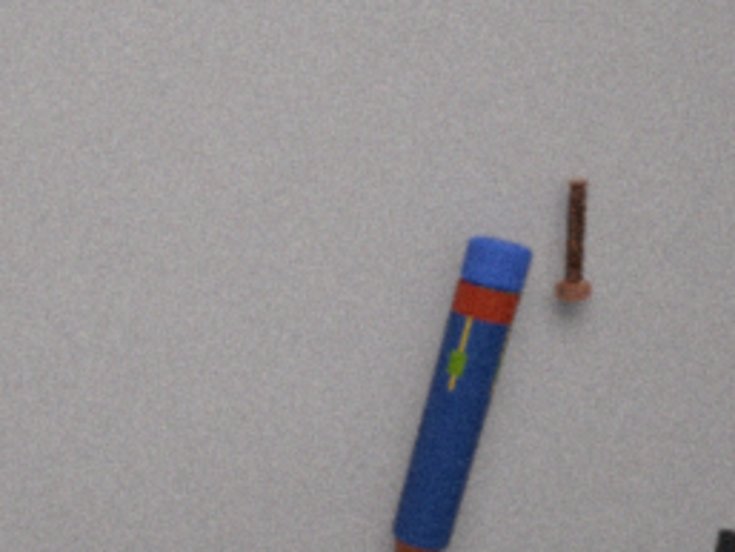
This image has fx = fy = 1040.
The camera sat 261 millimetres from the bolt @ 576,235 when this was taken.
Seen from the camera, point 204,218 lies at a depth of 241 millimetres.
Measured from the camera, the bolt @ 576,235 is 261 millimetres away.
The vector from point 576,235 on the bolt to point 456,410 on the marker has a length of 51 millimetres.
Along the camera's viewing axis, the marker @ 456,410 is 253 millimetres out.
